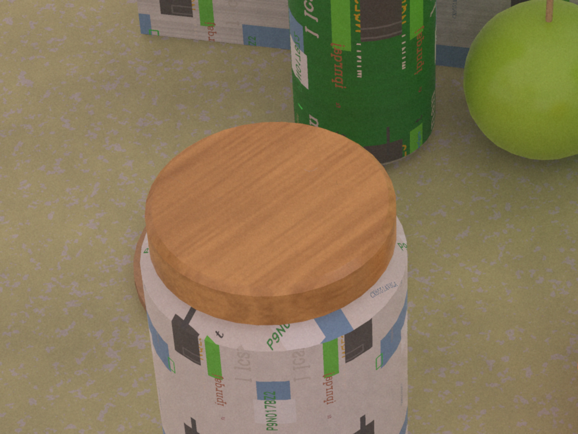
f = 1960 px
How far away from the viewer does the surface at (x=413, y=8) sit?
About 68.1 centimeters
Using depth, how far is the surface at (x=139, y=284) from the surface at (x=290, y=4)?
About 11.2 centimeters
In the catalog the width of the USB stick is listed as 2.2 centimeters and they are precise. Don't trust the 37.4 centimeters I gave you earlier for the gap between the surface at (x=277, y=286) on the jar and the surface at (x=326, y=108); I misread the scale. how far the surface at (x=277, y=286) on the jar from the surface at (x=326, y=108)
About 20.7 centimeters
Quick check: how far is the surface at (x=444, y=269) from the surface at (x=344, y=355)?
About 16.6 centimeters
